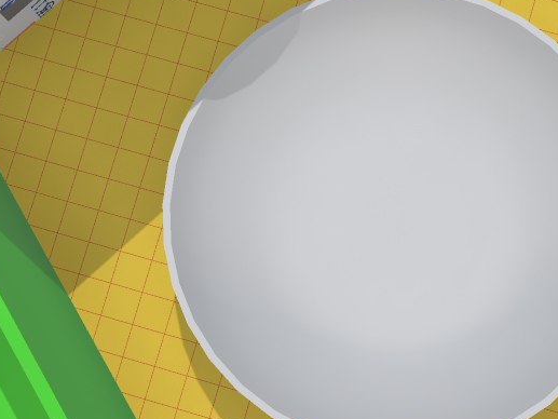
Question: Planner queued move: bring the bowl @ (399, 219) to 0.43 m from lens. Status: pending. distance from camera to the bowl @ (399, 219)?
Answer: Around 0.534 m.

